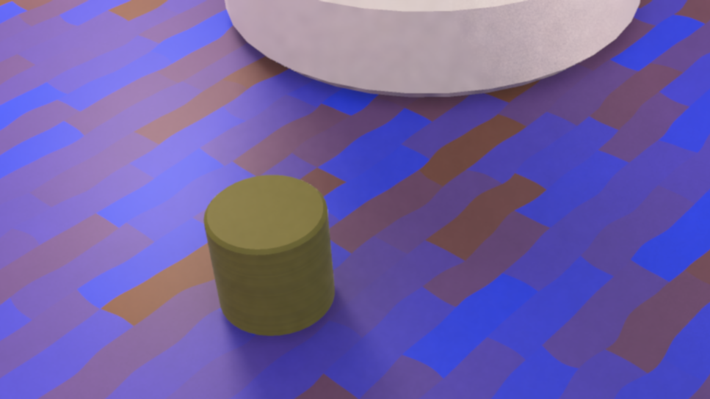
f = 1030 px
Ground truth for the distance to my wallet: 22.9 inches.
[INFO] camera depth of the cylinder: 8.7 inches
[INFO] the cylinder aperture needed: 1.1 inches
